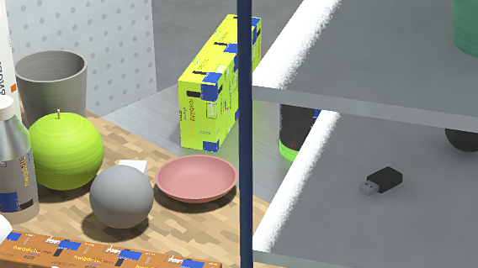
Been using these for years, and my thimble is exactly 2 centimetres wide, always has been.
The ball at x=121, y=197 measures 6 centimetres across.
